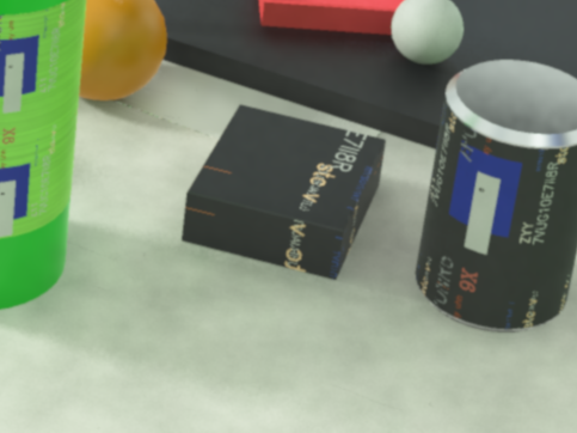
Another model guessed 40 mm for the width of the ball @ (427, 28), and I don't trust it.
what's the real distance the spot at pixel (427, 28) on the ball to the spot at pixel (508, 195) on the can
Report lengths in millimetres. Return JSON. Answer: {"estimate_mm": 217}
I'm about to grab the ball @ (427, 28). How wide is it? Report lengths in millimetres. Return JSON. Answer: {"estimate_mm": 39}
